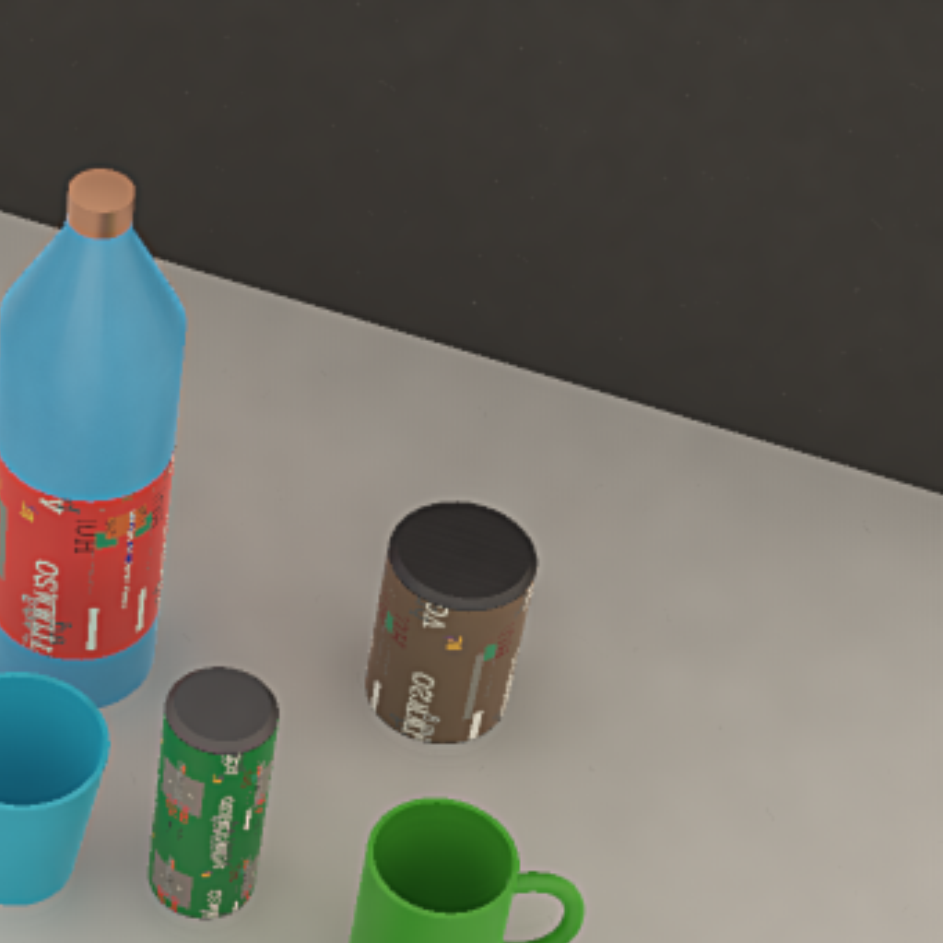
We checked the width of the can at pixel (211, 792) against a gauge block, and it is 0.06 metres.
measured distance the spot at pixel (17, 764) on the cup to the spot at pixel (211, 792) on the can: 0.16 metres
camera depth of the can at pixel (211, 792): 1.81 metres
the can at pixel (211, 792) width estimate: 0.06 metres
